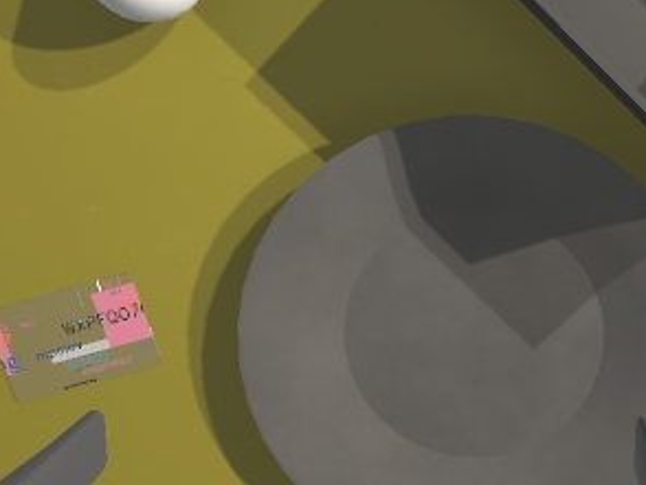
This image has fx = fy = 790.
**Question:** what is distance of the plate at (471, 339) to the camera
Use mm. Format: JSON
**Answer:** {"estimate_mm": 416}

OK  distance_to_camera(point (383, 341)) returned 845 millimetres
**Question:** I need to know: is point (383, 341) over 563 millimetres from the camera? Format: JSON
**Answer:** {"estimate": true}

